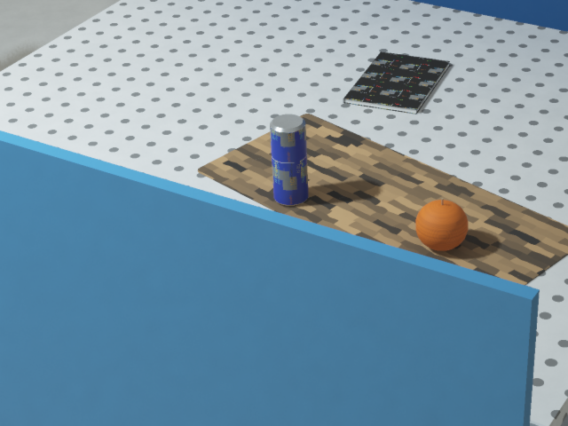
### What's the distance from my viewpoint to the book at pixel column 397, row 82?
2.33 m

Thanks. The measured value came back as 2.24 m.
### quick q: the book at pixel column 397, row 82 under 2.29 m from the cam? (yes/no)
yes

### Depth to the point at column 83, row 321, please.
1.71 m

